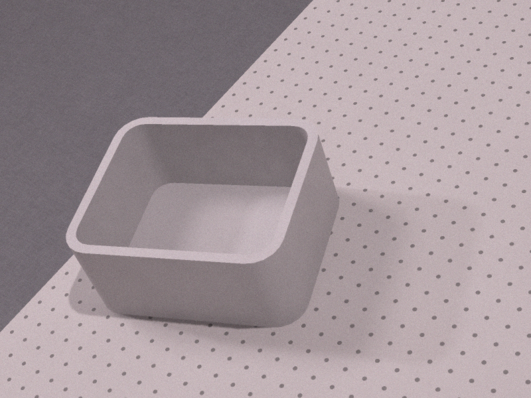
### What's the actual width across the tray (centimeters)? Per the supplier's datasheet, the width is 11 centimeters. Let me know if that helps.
11 centimeters.

